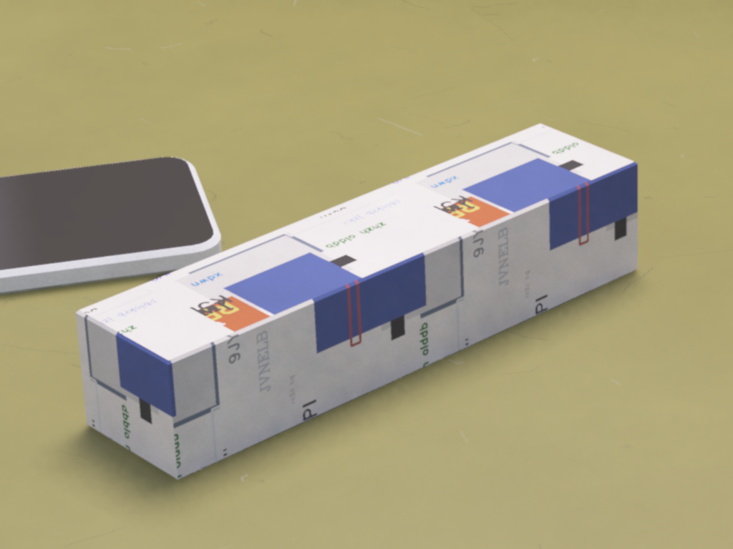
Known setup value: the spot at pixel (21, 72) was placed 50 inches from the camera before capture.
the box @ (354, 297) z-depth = 38.1 inches
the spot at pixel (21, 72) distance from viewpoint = 50 inches
